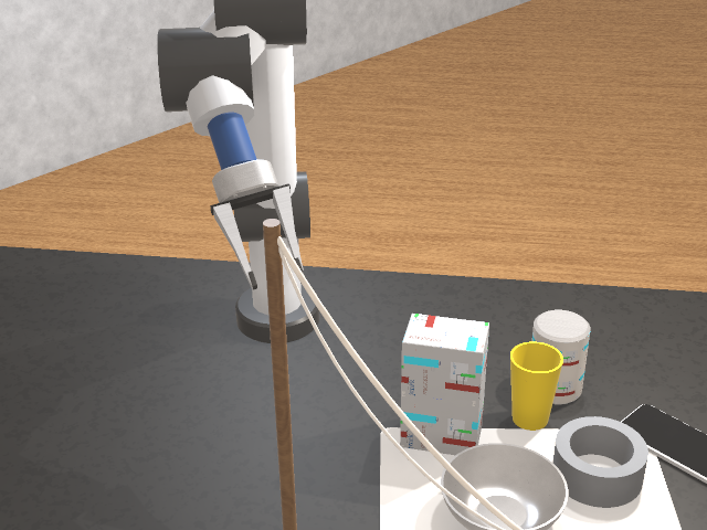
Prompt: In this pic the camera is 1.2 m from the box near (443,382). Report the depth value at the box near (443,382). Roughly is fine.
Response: The camera is 1.2 m from the box near (443,382).

